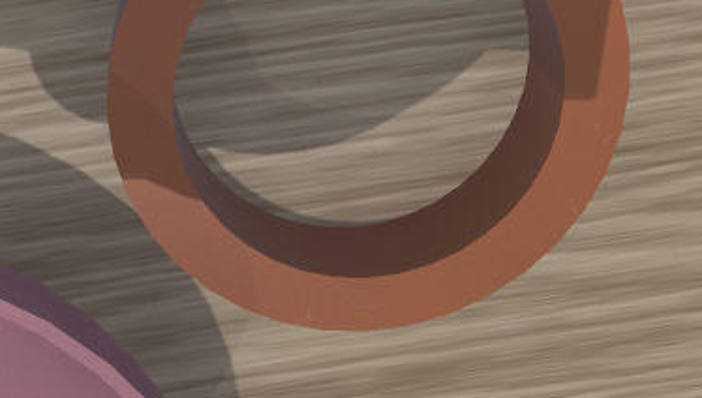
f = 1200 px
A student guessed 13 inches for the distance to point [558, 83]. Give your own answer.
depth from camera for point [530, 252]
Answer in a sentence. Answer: Seen from the camera, point [530, 252] lies at a depth of 9.9 inches.
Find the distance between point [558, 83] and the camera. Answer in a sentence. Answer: The camera is separated from point [558, 83] by 9.5 inches.
